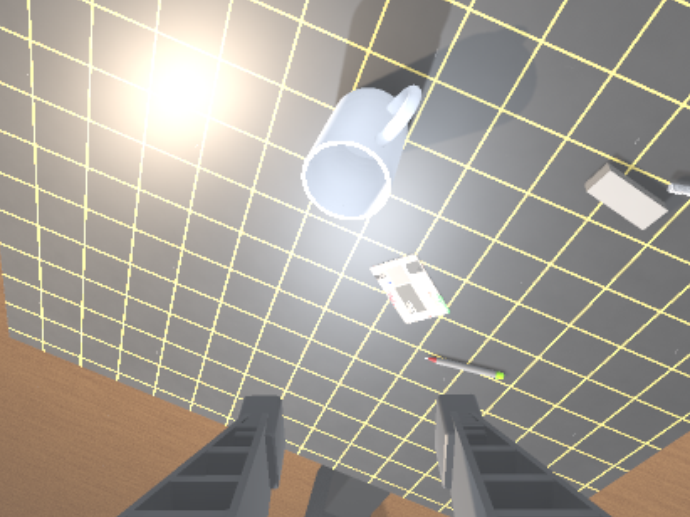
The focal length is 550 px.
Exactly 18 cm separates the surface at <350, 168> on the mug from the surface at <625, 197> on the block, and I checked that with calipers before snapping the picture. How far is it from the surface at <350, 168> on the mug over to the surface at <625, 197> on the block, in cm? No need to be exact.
18 cm
